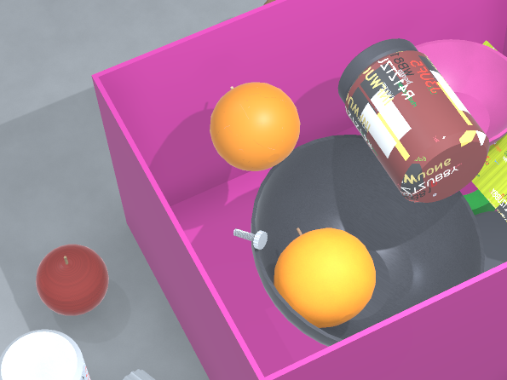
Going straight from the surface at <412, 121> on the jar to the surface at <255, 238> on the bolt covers 151 mm.
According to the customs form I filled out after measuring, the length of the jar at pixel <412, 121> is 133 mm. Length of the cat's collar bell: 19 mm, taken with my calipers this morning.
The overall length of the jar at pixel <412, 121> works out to 133 mm.
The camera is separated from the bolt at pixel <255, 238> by 1100 mm.
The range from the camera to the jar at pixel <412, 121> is 1088 mm.
